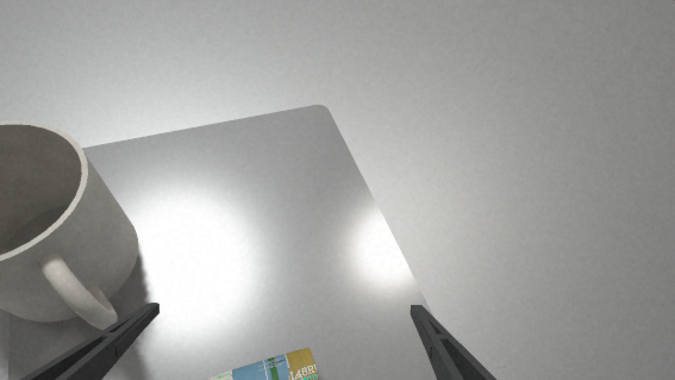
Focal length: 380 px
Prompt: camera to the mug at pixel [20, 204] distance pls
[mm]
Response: 261mm.

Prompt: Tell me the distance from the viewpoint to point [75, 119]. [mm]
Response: 334mm.

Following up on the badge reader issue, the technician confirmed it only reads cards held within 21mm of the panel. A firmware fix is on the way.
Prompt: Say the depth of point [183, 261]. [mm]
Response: 279mm.

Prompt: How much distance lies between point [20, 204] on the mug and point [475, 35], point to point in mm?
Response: 511mm.

